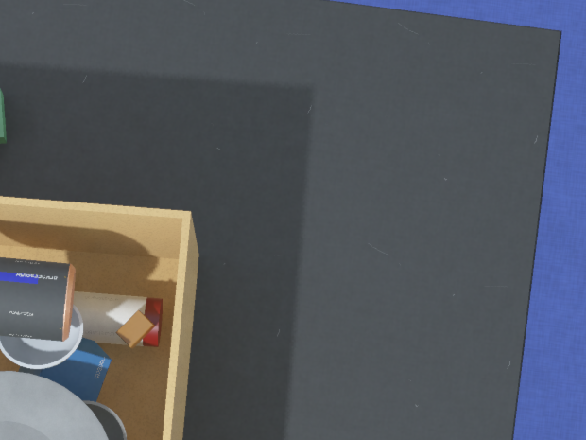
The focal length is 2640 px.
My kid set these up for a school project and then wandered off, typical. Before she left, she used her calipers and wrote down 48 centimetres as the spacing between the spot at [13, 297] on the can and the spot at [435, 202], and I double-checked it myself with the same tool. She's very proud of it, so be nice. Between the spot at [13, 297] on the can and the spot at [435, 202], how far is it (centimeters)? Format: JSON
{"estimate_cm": 48}
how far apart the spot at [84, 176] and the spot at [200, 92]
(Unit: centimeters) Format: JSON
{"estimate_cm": 15}
